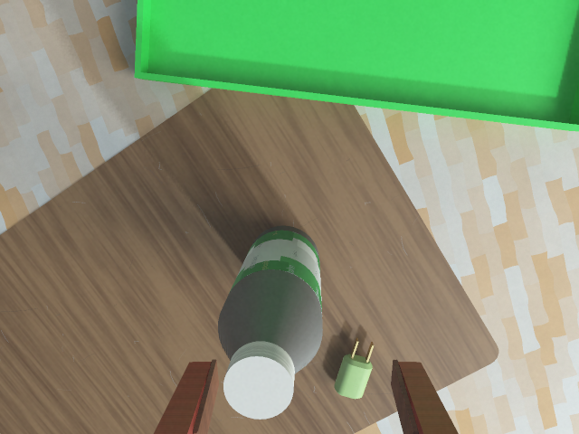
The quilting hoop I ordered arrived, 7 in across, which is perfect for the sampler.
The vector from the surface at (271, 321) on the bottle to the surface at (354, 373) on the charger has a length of 7 in.
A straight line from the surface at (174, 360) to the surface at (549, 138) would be 13.7 in long.
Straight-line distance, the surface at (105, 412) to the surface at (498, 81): 16.6 in.
